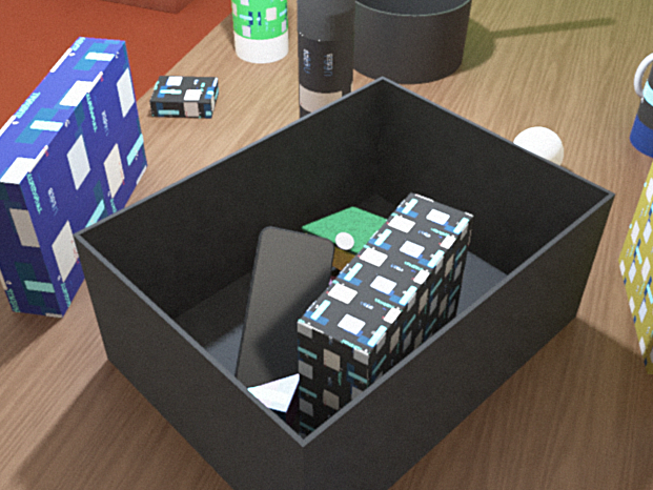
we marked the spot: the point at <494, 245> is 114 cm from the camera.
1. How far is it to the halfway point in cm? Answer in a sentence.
Going by the figure you gave, it's 57 cm.
